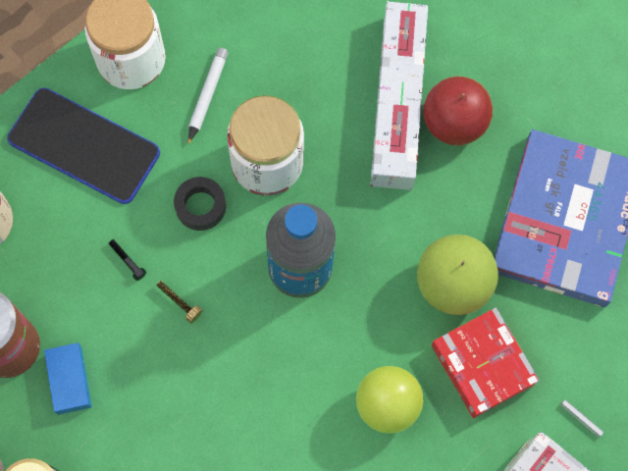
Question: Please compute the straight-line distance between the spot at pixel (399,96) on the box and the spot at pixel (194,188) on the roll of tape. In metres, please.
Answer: 0.24 m

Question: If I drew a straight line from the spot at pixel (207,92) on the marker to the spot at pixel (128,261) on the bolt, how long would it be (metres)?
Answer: 0.21 m

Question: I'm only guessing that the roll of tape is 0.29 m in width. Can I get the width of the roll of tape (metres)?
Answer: 0.05 m

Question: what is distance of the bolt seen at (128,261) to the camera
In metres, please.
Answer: 1.27 m

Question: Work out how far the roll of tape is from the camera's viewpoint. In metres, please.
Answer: 1.29 m

